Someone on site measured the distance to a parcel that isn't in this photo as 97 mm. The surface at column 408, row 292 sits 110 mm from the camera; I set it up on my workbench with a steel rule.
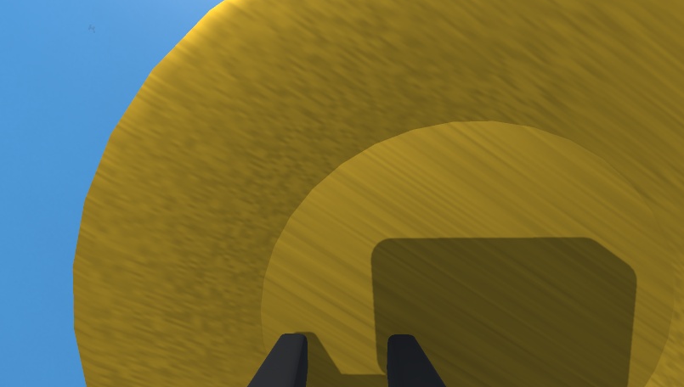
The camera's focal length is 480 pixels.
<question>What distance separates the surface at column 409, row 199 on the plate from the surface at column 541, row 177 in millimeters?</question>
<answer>29 mm</answer>
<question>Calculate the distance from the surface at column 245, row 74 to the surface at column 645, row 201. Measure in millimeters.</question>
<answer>87 mm</answer>
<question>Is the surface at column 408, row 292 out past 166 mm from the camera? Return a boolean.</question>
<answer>false</answer>
